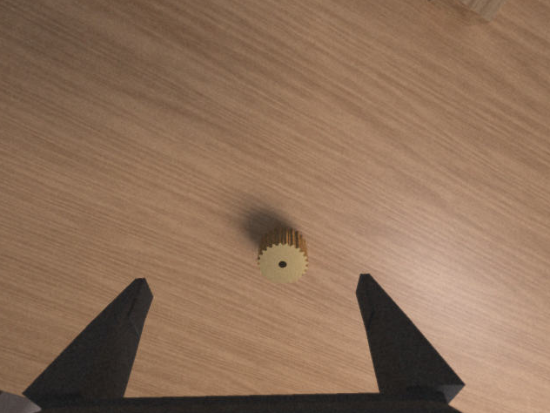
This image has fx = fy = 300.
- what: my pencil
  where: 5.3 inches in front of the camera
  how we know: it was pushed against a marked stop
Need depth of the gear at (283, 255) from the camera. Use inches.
7.5 inches
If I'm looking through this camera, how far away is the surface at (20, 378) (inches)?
11.6 inches
